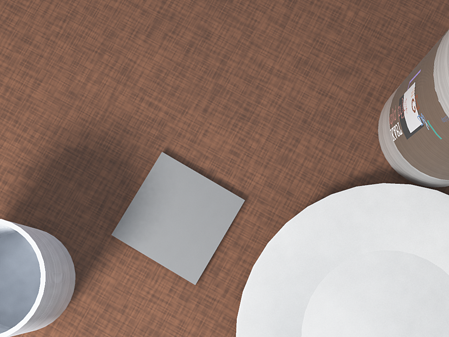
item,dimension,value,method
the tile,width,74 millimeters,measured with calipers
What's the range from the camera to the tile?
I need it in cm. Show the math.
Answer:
True size ≈ 7.4 cm (from the question)
Edges: (136, 193), (219, 242)
Size in the image = √((219 - 136)² + (242 - 193)²) = 96 px
Focal length ≈ 720 px
Depth = focal length · true size / size in the image = 720 · 7.4 / 96 = 55.5 cm
